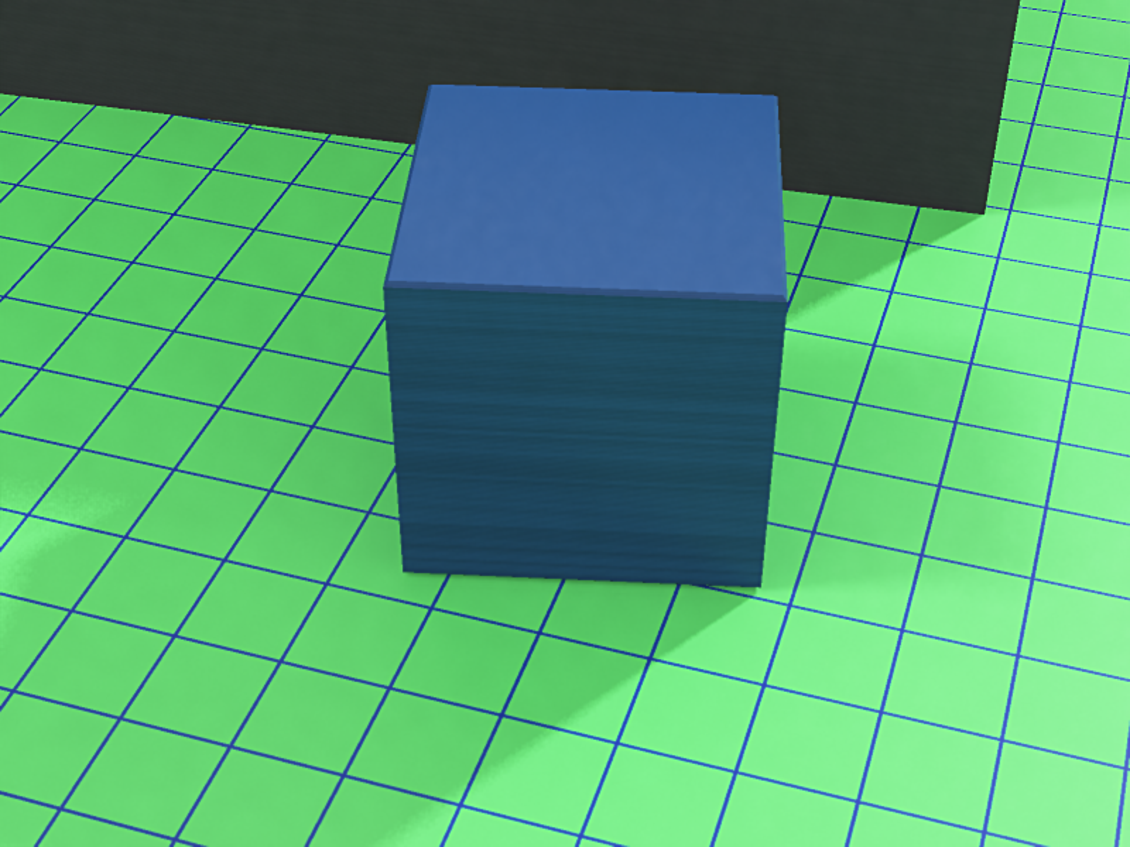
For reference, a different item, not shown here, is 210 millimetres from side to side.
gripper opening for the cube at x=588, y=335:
63 millimetres
